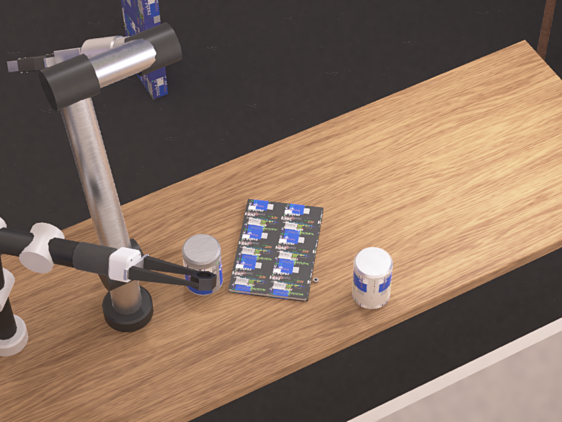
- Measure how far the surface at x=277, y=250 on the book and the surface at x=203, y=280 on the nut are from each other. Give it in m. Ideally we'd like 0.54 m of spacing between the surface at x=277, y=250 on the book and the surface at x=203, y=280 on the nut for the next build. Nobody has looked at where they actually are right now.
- 0.47 m
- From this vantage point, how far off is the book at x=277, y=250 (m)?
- 2.82 m
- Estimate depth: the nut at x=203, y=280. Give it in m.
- 2.36 m
